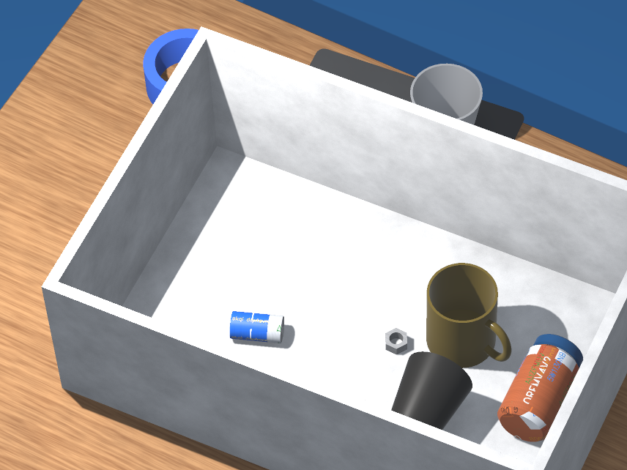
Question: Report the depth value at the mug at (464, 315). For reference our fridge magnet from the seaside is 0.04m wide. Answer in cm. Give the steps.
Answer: Actual span ≈ 8.5 cm
Edge pixels: (426, 321), (496, 309)
Apparent span = √((496 − 426)² + (321 − 309)²) = 71 px
Focal length ≈ 2870 px
Distance = focal length × actual span ÷ apparent span = 2870 × 8.5 ÷ 71 = 343.6 cm
